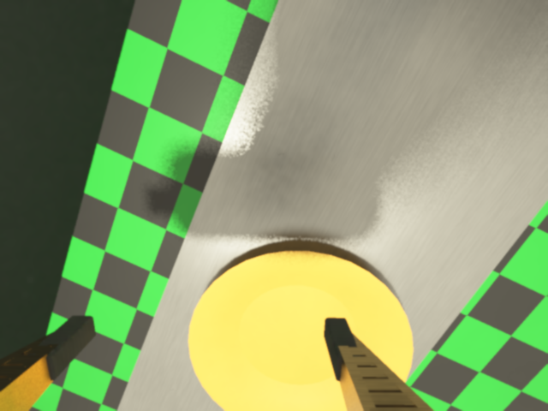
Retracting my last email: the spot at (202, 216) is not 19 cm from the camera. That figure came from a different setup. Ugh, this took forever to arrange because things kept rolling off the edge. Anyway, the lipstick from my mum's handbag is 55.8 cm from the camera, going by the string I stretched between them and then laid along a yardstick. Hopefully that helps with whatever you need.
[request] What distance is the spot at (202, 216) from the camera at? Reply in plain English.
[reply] Around 24.5 cm.
